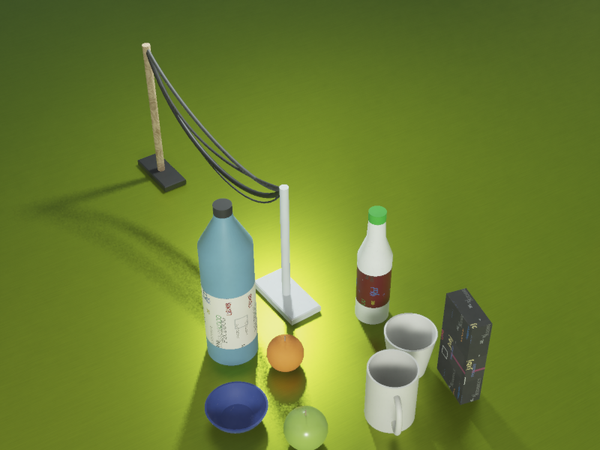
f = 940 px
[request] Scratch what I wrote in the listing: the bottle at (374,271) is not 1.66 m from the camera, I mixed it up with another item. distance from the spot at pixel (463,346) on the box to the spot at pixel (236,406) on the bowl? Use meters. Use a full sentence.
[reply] The spot at pixel (463,346) on the box and the spot at pixel (236,406) on the bowl are 0.38 m apart.
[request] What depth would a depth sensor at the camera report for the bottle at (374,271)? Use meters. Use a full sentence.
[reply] In camera coordinates, the bottle at (374,271) has a depth of 1.57 m.
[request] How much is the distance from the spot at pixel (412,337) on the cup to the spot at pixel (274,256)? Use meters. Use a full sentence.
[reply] In the real scene, the spot at pixel (412,337) on the cup and the spot at pixel (274,256) are separated by 0.35 m, point to point.
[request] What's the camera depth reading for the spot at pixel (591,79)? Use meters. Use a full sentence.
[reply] The z-distance from the camera to the spot at pixel (591,79) is 2.3 m.
